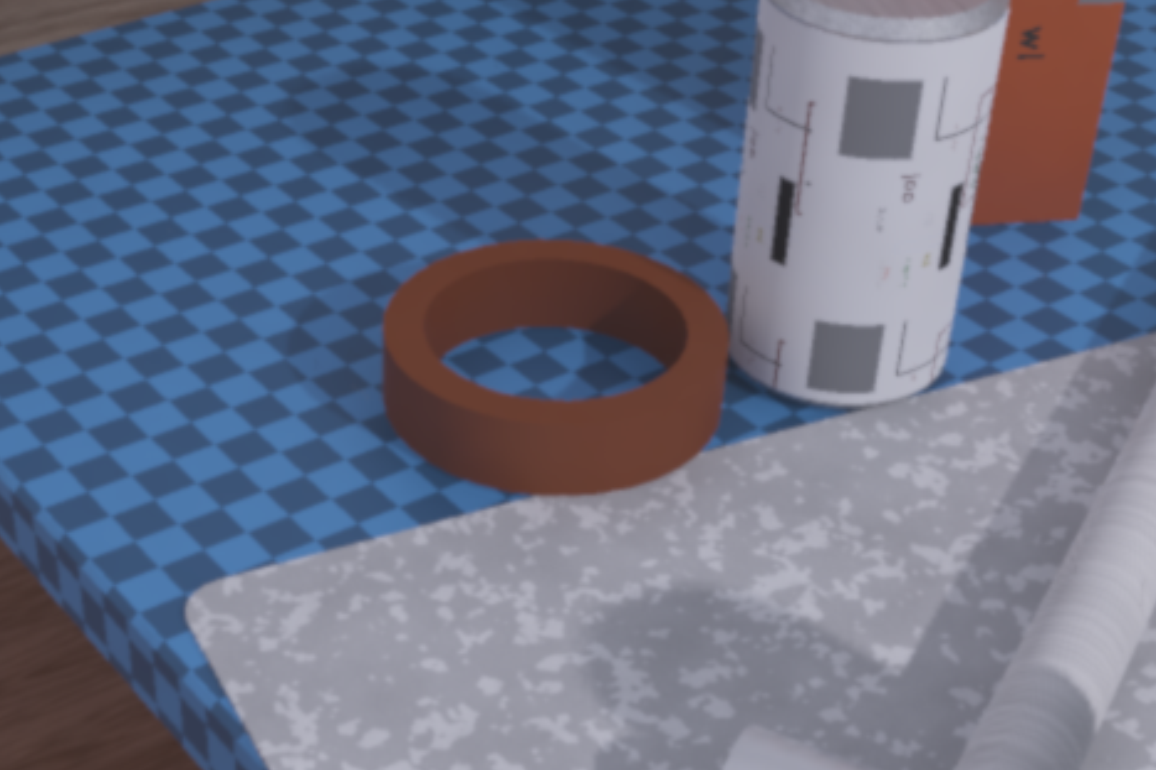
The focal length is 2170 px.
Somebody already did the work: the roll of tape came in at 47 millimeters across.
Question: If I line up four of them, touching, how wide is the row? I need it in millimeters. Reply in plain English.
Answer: That would be 188 millimeters.

